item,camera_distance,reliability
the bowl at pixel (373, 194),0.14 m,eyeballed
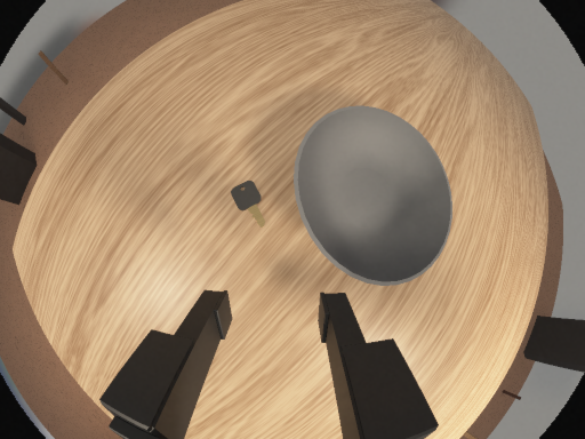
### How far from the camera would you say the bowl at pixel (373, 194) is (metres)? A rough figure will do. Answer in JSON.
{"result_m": 0.19}

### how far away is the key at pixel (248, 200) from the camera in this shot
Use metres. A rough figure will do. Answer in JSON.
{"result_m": 0.17}

